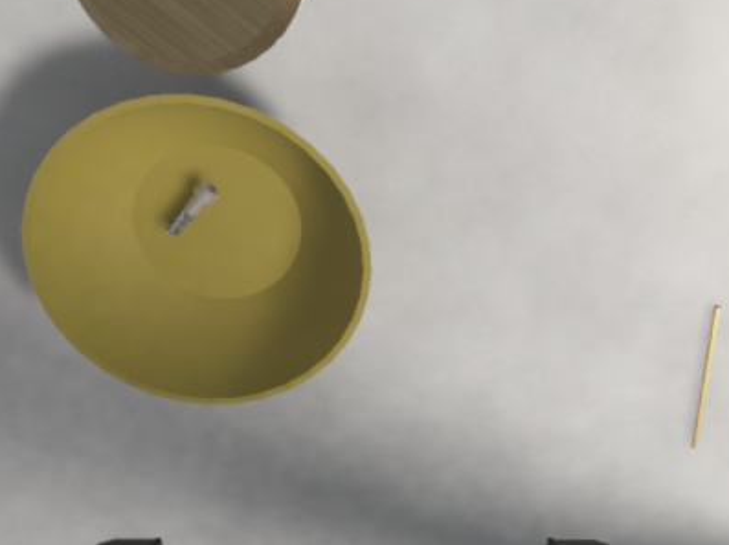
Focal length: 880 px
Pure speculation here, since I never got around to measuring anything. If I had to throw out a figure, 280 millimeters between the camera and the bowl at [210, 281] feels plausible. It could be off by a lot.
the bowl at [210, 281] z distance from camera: 375 millimeters
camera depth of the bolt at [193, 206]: 351 millimeters
